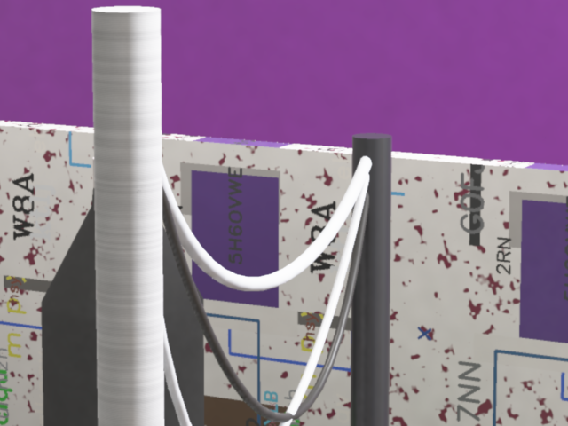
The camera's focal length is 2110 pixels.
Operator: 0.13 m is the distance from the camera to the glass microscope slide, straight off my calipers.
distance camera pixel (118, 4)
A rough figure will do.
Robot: approximately 5.19 m
